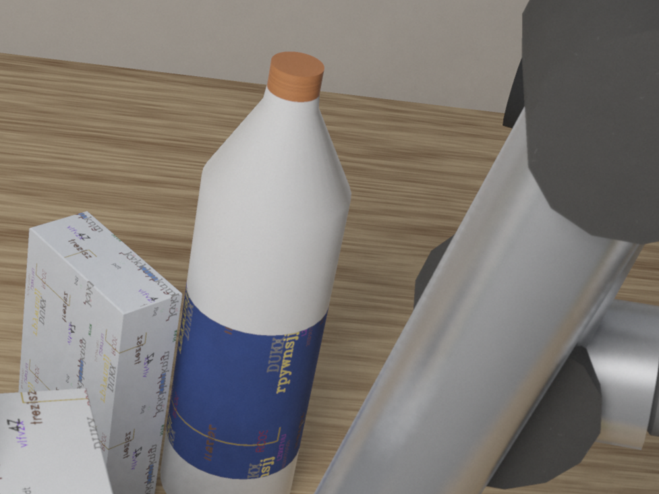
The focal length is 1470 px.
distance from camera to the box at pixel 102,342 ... 87cm
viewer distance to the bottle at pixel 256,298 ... 85cm
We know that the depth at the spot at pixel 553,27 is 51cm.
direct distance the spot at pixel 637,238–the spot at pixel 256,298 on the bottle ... 31cm
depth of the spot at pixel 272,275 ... 78cm
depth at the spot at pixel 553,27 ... 51cm
